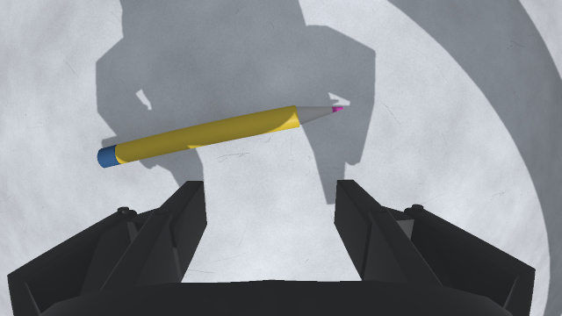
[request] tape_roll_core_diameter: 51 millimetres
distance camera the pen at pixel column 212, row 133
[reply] I'd estimate 127 millimetres.
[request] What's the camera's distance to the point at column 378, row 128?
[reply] 142 millimetres from the camera.
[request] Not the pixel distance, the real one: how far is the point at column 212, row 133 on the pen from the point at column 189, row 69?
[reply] About 35 millimetres.
